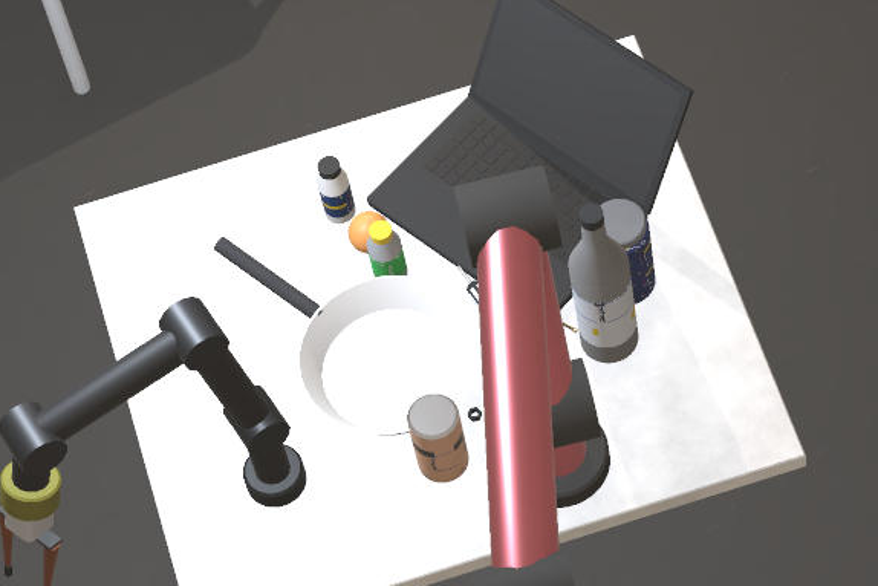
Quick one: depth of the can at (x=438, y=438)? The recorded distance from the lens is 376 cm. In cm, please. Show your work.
Distance ≈ 376.0 cm (as stated)
There's nothing to calculate: the depth is 376.0 cm.
